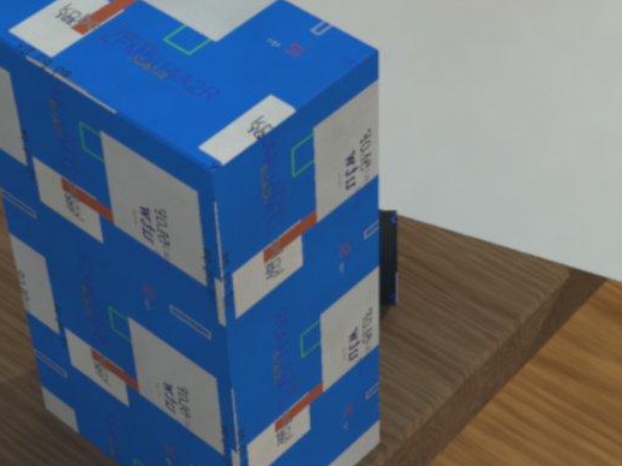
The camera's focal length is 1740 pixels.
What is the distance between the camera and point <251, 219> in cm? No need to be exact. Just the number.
44
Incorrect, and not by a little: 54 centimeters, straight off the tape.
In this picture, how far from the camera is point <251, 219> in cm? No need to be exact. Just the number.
54
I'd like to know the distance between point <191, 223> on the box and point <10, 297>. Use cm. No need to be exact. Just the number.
24
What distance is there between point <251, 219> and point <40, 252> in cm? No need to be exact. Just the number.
12
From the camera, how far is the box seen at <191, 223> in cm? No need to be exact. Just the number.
54
